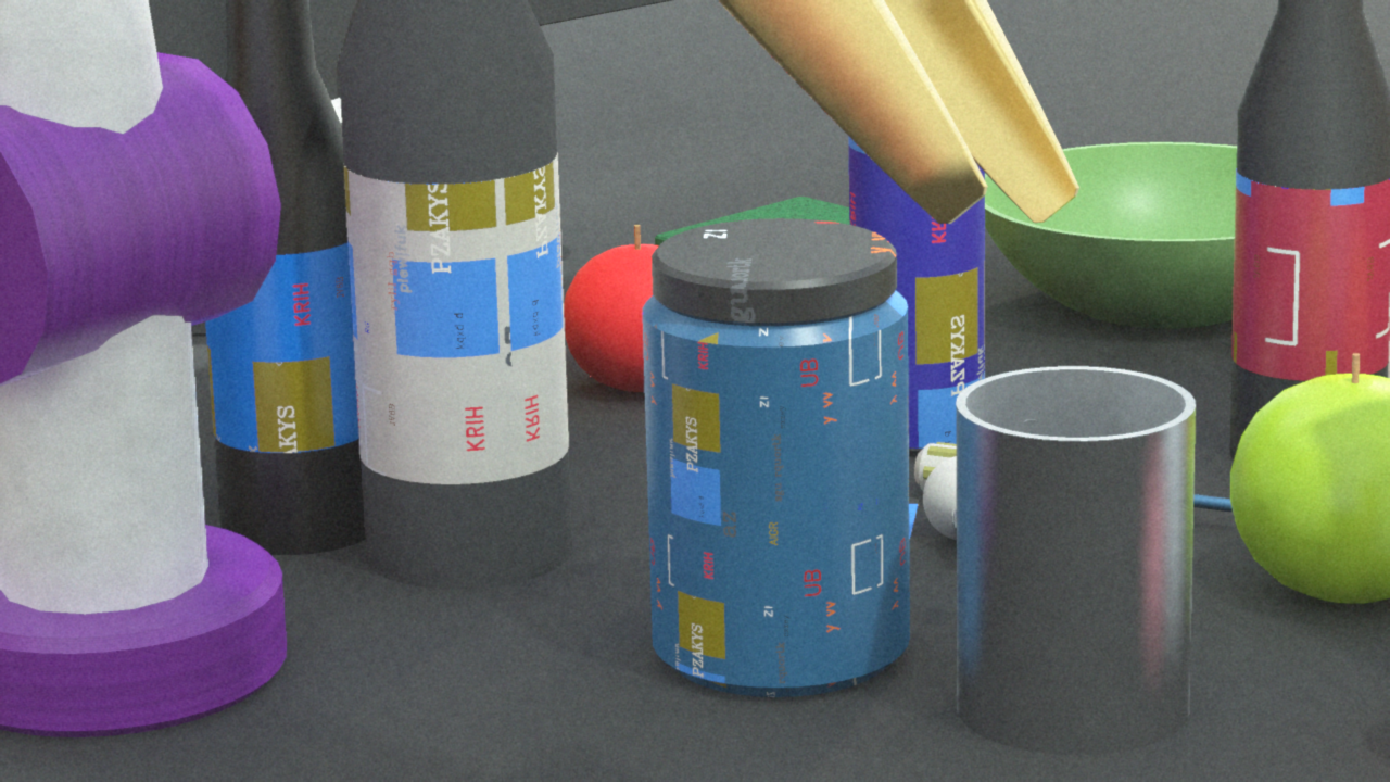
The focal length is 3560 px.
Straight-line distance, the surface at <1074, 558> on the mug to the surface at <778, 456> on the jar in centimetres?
10.4cm
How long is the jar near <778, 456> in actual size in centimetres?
16cm
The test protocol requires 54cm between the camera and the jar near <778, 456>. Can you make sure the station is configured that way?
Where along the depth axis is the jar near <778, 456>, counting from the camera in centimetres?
114.3cm
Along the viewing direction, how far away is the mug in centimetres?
110.4cm
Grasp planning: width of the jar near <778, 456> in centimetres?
8.6cm
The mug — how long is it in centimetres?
12.8cm
